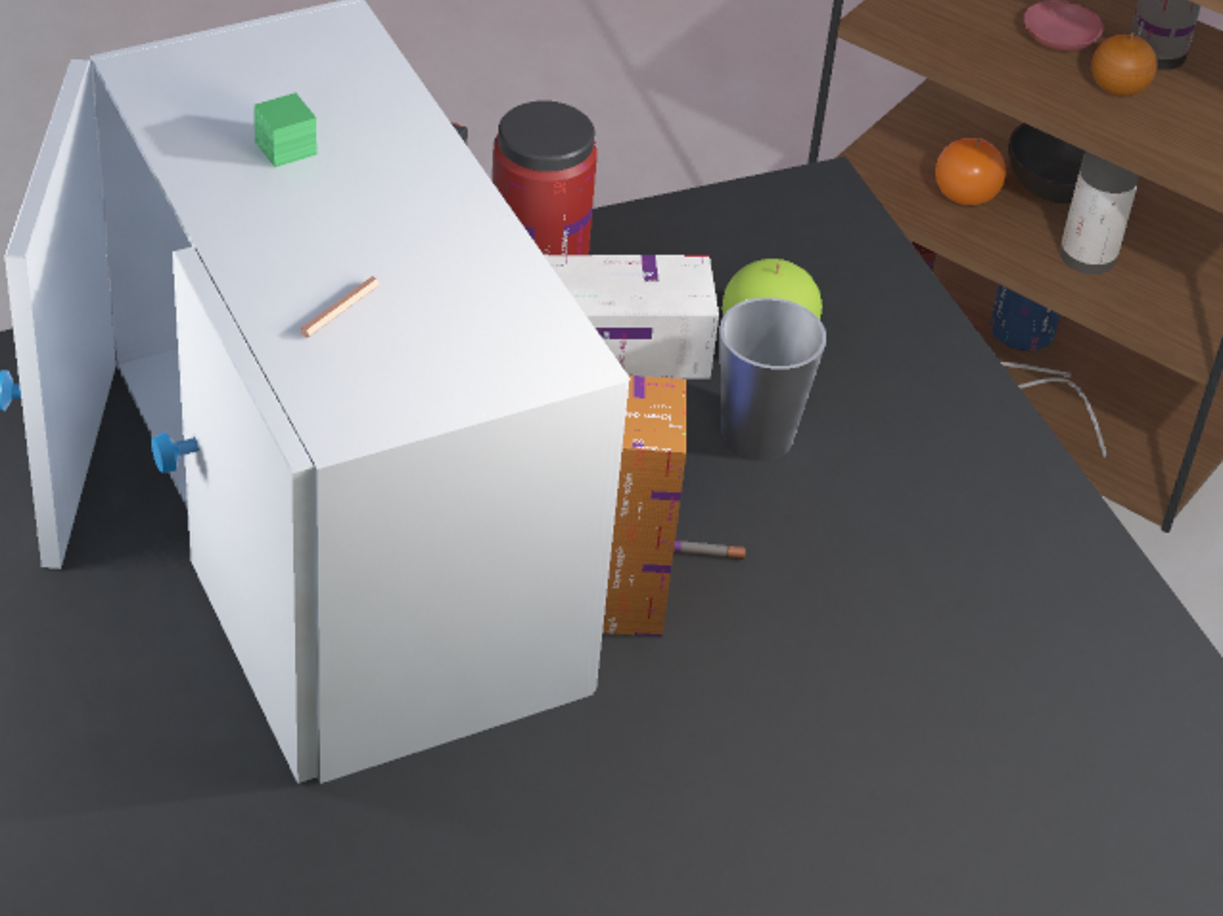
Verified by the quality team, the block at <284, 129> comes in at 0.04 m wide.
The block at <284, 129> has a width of 0.04 m.
